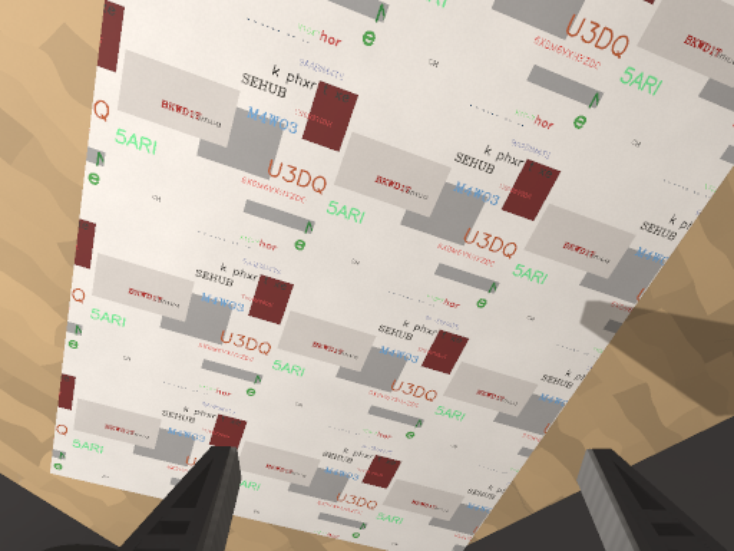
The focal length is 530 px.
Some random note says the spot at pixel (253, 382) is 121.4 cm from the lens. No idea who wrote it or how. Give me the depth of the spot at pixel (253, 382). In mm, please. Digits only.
227
